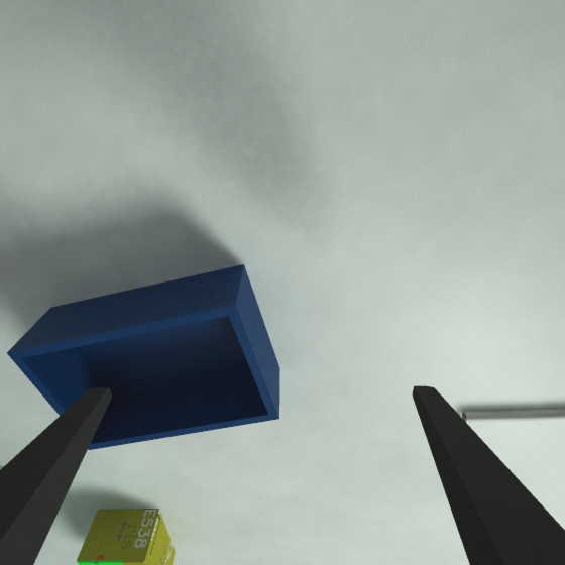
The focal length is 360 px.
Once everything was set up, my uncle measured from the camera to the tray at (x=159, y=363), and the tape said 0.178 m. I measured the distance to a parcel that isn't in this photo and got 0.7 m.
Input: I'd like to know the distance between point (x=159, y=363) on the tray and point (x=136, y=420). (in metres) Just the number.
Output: 0.028
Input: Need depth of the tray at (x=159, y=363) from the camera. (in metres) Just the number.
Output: 0.178
